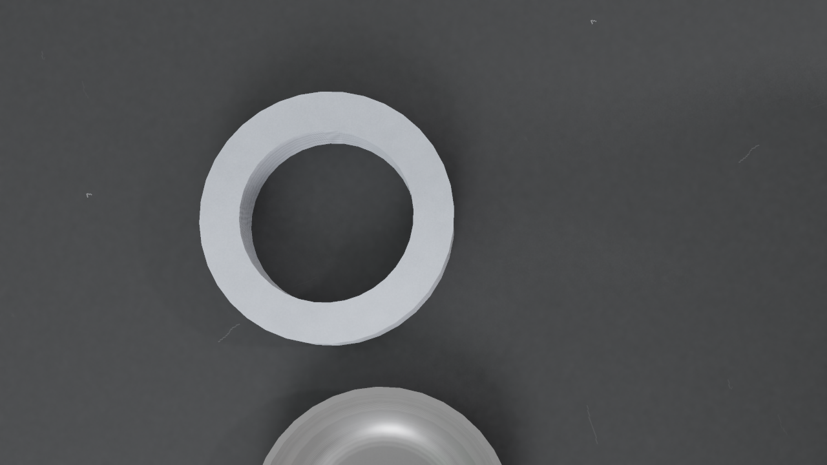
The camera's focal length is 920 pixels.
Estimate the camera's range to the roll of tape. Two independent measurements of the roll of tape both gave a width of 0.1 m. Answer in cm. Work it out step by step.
True size ~ 10.0 cm (from the question)
Edge pixels: (199, 218), (453, 218)
Size in pixels = 453 - 199 = 254 px
Depth = focal length * true size / size in pixels = 920 * 10.0 / 254 = 36.2 cm
